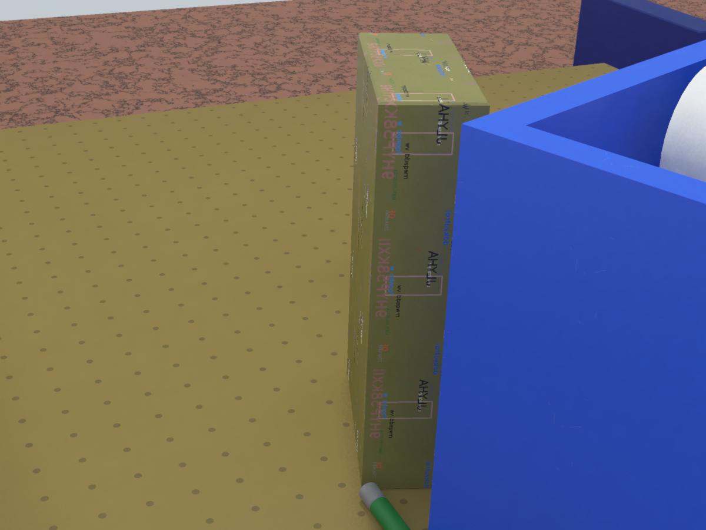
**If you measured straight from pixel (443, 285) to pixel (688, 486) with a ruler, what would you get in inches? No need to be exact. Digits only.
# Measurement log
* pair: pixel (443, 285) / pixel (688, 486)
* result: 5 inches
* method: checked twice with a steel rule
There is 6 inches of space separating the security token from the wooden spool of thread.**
5

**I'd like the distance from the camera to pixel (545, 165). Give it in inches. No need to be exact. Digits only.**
12

